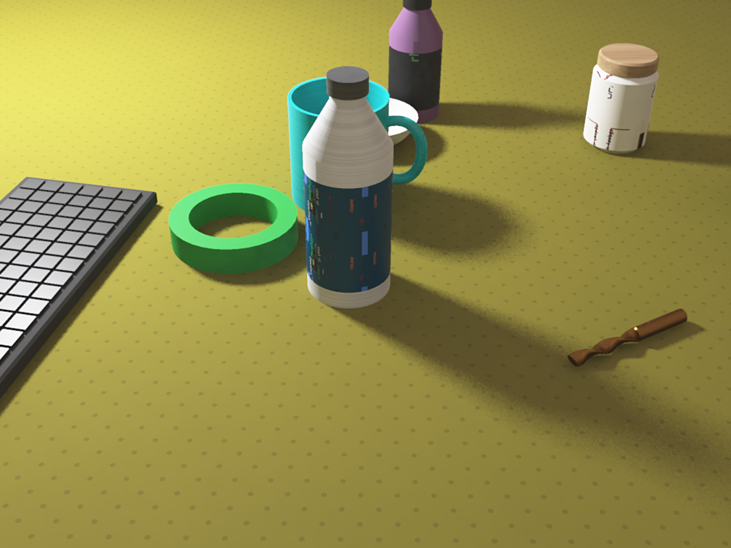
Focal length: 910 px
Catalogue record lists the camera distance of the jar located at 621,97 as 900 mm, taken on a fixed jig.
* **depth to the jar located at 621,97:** 900 mm
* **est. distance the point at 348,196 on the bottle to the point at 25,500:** 293 mm
